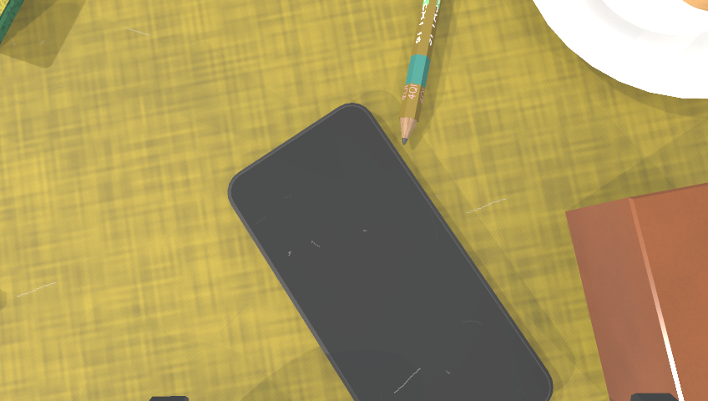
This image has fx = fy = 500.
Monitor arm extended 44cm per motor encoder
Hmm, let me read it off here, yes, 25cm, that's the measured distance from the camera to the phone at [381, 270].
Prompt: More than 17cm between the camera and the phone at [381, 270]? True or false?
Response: true

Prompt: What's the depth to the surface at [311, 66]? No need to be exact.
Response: 27cm.

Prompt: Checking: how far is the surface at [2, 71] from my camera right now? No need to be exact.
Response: Depth: 28cm.

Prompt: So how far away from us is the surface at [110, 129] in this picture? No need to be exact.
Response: 27cm.

